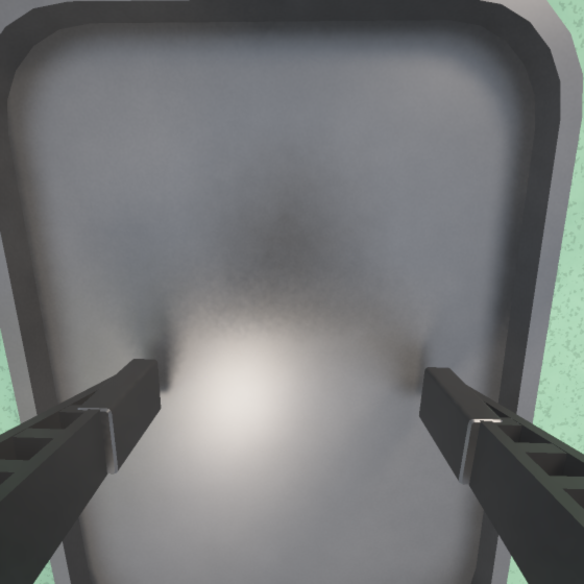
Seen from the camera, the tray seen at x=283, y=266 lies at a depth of 101 mm.
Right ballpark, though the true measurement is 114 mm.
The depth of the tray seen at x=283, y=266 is 114 mm.
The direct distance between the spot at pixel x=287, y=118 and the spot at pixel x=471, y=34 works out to 60 mm.
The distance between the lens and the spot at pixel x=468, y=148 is 106 mm.
